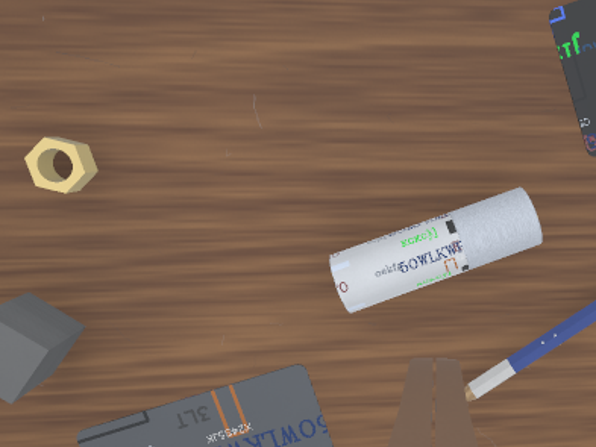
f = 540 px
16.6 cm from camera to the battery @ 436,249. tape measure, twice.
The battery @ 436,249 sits 16.6 cm from the camera.
